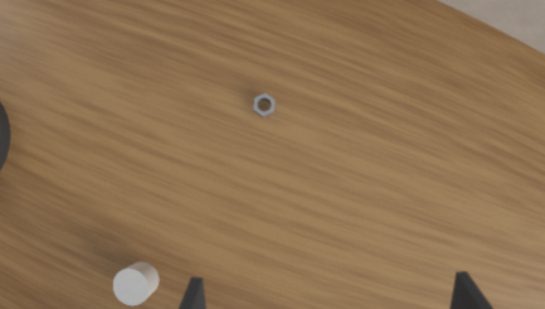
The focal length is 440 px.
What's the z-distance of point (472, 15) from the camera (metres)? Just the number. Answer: 0.361
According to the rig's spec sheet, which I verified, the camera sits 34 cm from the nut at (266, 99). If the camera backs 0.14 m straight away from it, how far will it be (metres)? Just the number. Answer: 0.48
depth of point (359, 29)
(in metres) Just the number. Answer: 0.355
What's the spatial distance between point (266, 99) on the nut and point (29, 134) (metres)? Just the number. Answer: 0.205
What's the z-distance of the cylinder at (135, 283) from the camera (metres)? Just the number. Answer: 0.293
